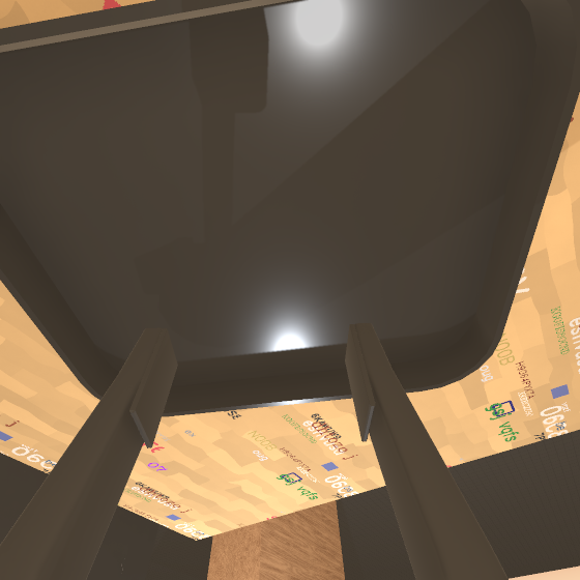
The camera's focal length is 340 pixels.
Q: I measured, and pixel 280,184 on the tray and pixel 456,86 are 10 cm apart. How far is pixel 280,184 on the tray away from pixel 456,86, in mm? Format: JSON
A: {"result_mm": 100}
